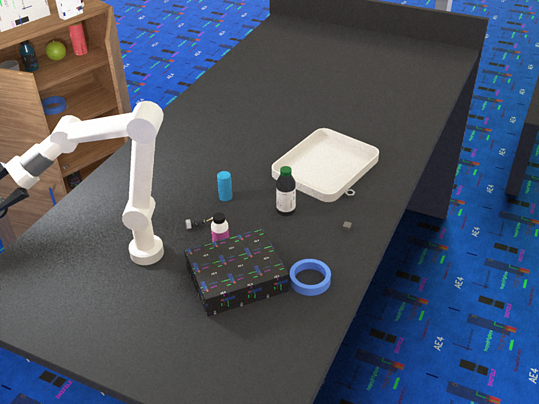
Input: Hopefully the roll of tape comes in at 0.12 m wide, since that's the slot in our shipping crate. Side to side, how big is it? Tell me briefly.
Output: It measures about 0.1 m.
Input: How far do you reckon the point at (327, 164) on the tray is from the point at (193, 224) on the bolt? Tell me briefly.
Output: Roughly 0.46 m.
